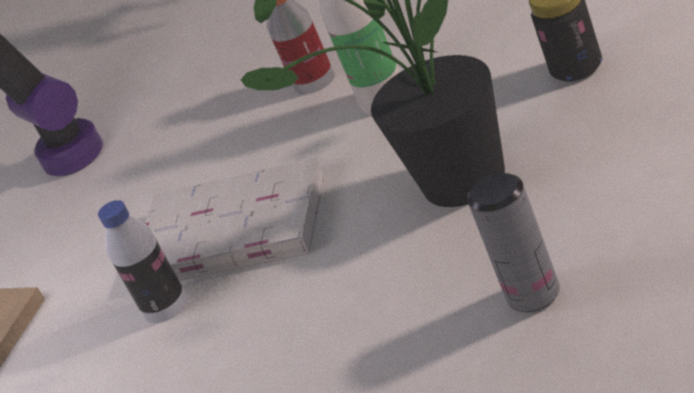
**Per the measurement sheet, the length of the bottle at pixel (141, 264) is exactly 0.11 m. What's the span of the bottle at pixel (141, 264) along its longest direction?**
0.11 m

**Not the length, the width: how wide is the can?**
0.04 m

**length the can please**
0.11 m

